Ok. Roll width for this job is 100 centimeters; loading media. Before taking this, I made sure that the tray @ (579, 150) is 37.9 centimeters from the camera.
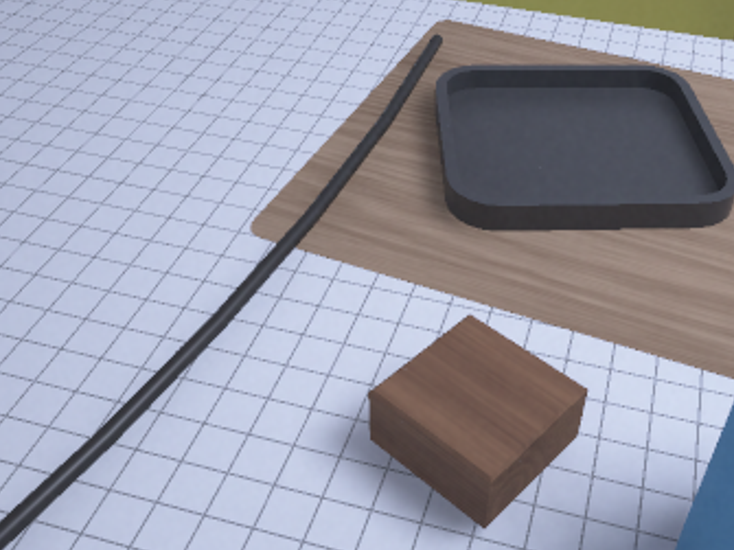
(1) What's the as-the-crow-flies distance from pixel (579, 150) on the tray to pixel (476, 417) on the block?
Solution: It comes to 17.8 centimeters.
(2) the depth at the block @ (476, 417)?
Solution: The camera is 24.2 centimeters from the block @ (476, 417).
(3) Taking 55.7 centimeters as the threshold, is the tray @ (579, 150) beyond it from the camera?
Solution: No
